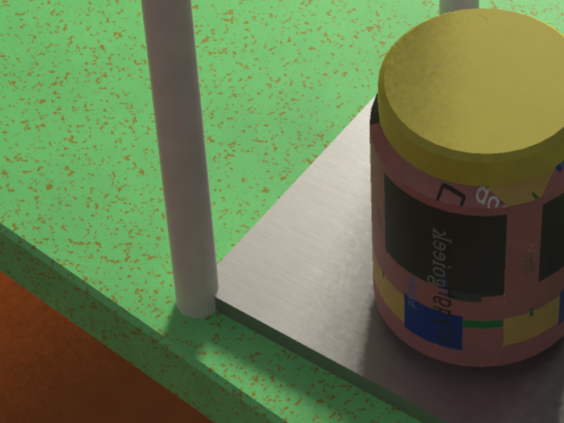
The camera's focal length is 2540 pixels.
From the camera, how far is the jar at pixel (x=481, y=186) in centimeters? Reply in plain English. That's 79.4 centimeters.
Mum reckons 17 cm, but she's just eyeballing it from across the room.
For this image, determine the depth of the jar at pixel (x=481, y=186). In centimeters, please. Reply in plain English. 79.4 centimeters.
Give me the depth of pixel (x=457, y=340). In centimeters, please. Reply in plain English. Maybe 84.8 centimeters.
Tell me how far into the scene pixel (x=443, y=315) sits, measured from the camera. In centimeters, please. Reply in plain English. Roughly 84 centimeters from the viewpoint.
